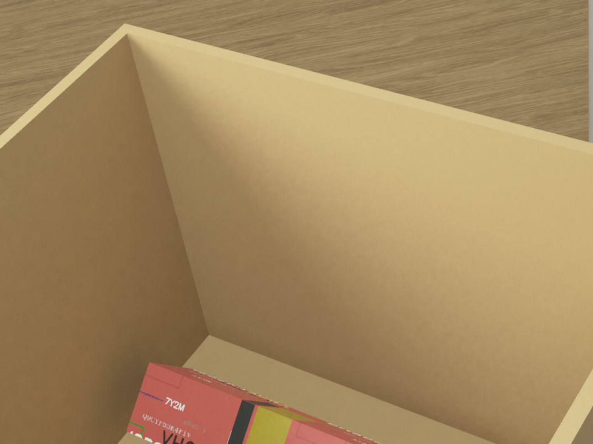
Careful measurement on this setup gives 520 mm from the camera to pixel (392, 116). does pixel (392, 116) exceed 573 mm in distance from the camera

no

